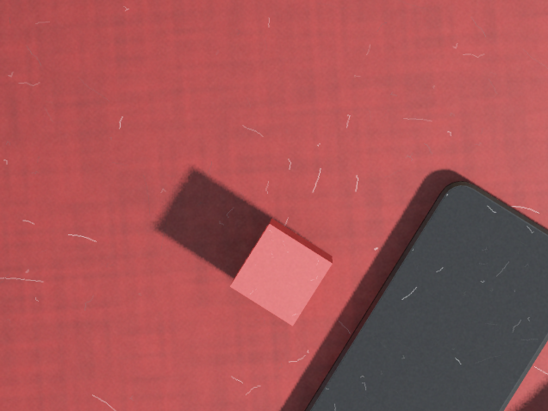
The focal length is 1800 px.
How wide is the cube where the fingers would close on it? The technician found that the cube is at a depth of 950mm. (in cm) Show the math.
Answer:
Depth ≈ 95.0 cm (given)
Edge pixels: (251, 252), (313, 291)
Apparent size = √((313 - 251)² + (291 - 252)²) = 73 px
Actual size = depth · apparent size / focal length = 95.0 · 73 / 1800 = 3.9 cm
